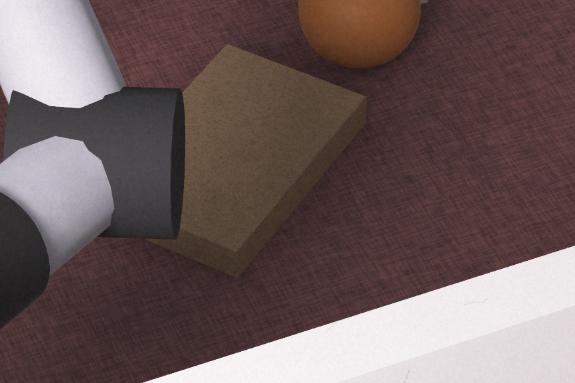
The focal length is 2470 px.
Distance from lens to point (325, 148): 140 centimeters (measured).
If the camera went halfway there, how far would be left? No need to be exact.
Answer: 70 centimeters
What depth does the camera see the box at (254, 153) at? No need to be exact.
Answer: 139 centimeters
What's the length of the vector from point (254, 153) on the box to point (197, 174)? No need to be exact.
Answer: 4 centimeters
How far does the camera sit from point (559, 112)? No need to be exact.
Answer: 145 centimeters
